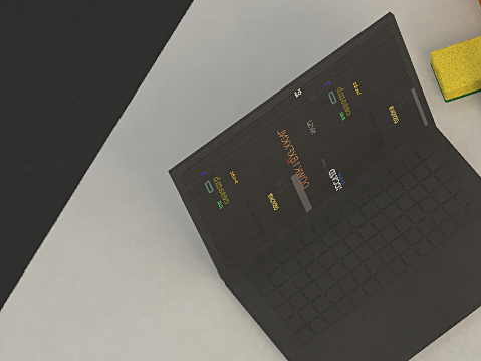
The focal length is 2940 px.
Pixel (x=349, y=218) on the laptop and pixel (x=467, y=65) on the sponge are 23cm apart.
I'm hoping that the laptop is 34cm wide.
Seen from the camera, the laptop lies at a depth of 341cm.
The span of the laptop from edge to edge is 31cm.
